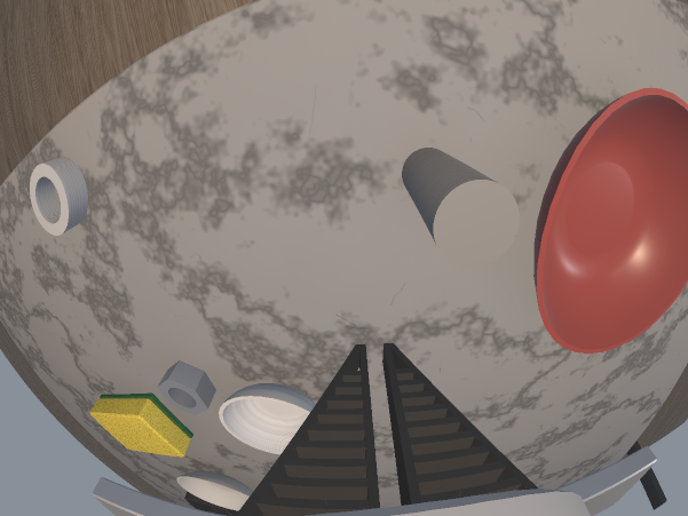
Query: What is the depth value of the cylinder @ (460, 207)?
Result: About 7.6 centimeters from the camera.
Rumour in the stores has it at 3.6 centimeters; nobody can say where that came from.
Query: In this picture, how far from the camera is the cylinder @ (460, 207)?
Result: The cylinder @ (460, 207) sits about 7.6 centimeters away.
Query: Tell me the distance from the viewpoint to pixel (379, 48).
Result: Roughly 11.3 centimeters from the viewpoint.
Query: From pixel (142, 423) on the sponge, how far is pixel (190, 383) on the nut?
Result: Just about 9.5 centimeters.
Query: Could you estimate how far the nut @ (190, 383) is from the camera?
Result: The nut @ (190, 383) sits about 19.5 centimeters away.
